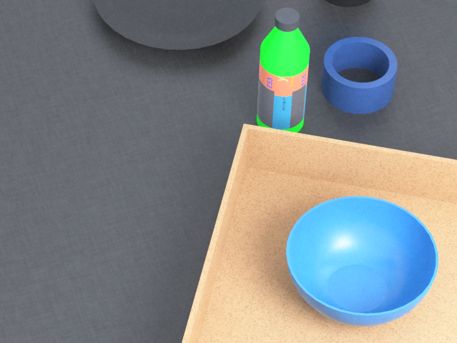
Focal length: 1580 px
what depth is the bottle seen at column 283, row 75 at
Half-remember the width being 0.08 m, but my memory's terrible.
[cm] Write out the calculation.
Actual size ≈ 6.1 cm
Endpoints: (259, 67), (307, 71)
Apparent size = √((307 - 259)² + (71 - 67)²) = 48 px
Distance = focal length · actual size / apparent size = 1580 · 6.1 / 48 = 200.8 cm
